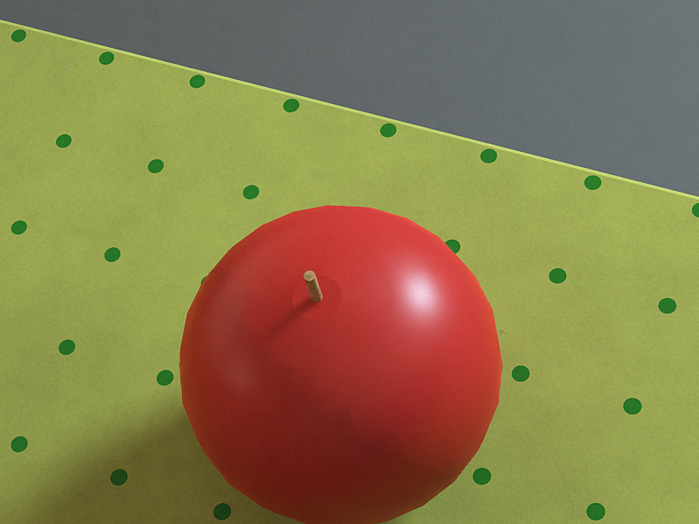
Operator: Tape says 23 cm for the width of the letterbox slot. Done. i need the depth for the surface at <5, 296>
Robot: About 50.6 cm
